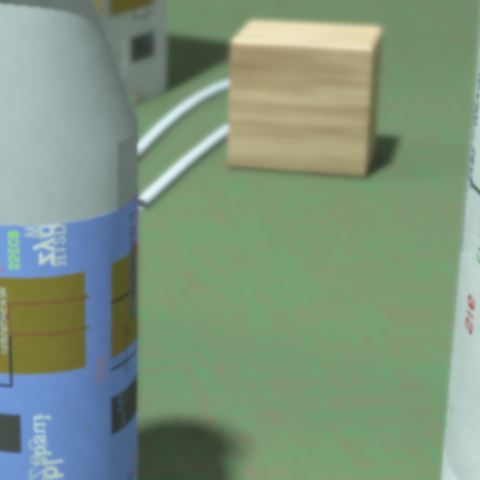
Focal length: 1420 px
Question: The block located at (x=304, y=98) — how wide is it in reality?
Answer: about 6.2 centimeters

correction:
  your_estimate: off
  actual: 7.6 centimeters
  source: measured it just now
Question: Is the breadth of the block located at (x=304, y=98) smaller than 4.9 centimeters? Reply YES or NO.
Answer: NO

